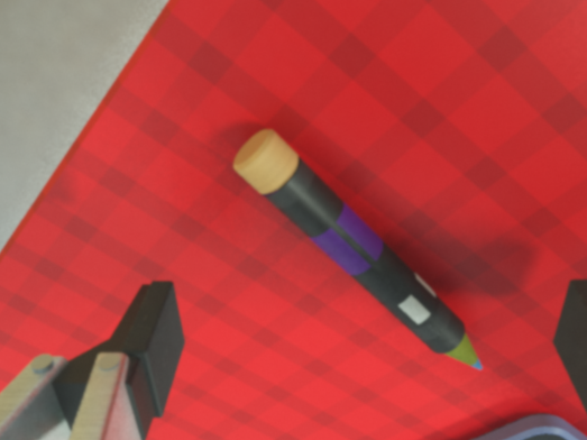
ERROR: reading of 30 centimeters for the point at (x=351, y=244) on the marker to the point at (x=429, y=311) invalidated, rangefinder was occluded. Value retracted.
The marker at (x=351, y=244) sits 15 centimeters from the camera.
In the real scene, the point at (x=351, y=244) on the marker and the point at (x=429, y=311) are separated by 4 centimeters, point to point.
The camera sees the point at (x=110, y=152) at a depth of 15 centimeters.
